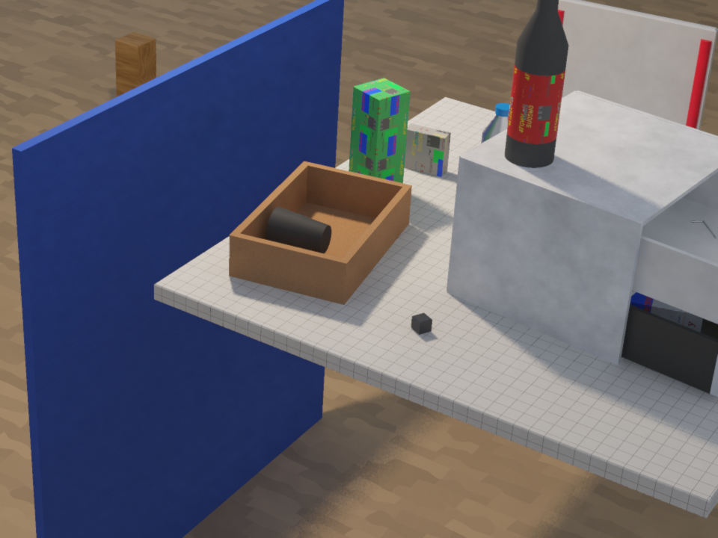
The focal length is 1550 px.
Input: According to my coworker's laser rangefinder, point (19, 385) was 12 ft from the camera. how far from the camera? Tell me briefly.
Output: The distance between the lens and point (19, 385) is 12 ft.
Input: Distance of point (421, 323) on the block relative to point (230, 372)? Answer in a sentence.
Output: The vector from point (421, 323) on the block to point (230, 372) has a length of 3.2 ft.
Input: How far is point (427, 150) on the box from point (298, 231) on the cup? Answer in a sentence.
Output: The direct distance between point (427, 150) on the box and point (298, 231) on the cup works out to 1.3 ft.
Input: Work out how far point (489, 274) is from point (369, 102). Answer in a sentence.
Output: In the real scene, point (489, 274) and point (369, 102) are separated by 1.4 ft, point to point.
